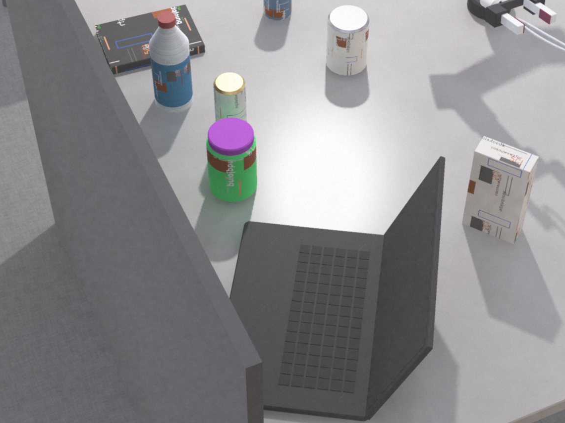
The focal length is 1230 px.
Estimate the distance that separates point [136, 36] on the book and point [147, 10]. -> approx. 0.1 m
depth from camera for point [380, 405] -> approx. 1.73 m
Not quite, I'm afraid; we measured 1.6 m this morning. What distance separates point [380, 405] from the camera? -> 1.6 m
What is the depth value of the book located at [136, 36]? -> approx. 2.1 m
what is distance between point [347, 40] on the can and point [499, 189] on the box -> approx. 0.4 m
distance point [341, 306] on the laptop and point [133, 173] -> approx. 0.4 m
